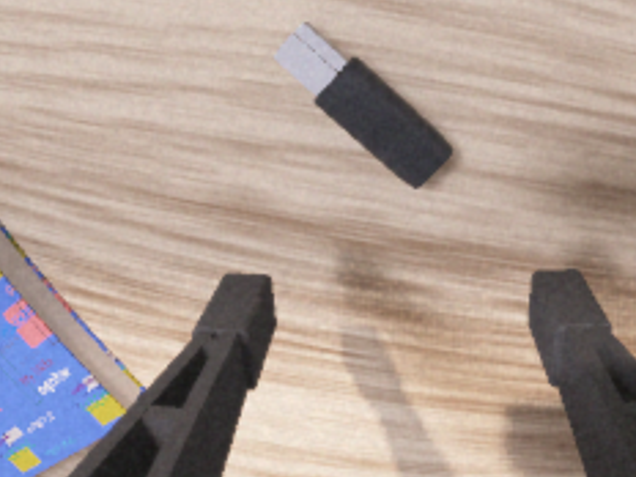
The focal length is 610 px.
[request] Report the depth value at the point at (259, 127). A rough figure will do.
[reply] 0.16 m
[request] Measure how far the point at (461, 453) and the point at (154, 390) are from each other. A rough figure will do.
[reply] 0.15 m
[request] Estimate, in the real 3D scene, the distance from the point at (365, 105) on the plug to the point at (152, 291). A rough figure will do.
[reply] 0.09 m
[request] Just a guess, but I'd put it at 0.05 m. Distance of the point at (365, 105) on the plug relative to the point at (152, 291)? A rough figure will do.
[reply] 0.09 m
